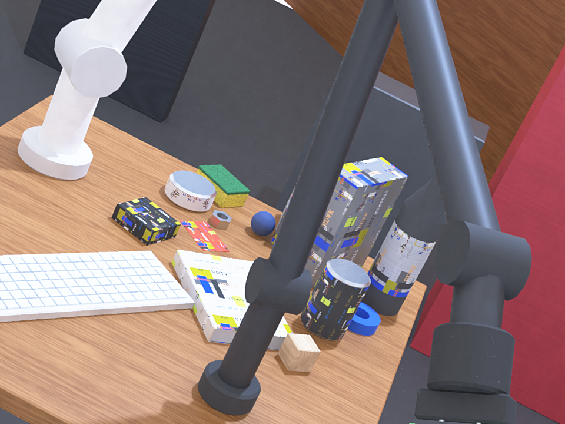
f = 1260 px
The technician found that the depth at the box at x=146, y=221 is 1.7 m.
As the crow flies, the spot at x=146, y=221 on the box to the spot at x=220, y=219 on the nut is 0.15 m.
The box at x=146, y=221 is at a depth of 1.7 m.
